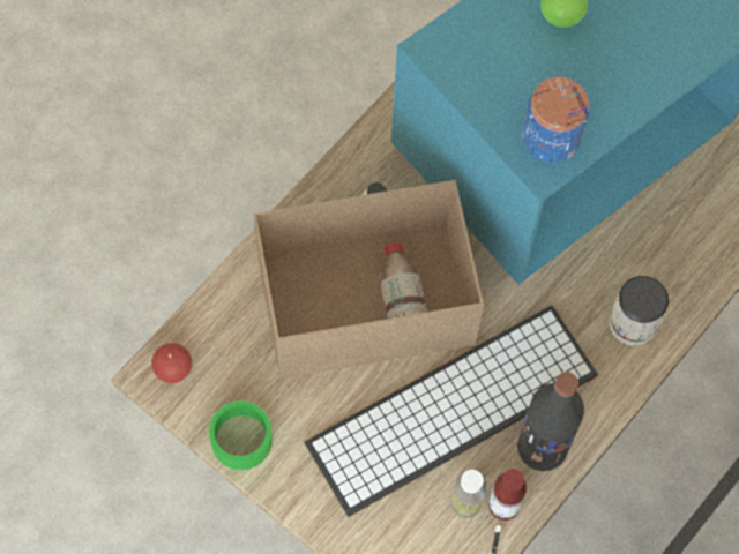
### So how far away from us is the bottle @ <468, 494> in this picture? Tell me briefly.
I'd estimate 2.53 metres.

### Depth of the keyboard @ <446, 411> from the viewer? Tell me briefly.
That's 2.67 metres.

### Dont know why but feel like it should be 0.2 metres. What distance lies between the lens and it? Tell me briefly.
That's 2.67 metres.

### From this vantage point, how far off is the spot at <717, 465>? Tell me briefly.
It's 3.46 metres away.

